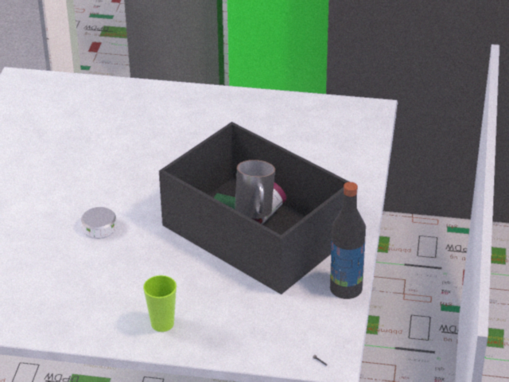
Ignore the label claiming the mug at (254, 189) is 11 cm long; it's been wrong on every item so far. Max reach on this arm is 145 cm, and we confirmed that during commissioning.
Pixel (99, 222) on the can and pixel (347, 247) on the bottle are 64 cm apart.
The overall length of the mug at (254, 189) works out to 14 cm.
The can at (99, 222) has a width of 8 cm.
